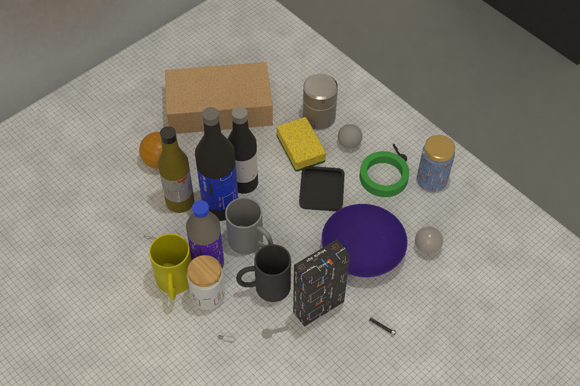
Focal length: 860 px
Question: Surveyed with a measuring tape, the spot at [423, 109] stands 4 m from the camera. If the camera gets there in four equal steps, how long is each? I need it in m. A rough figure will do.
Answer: 1 m.

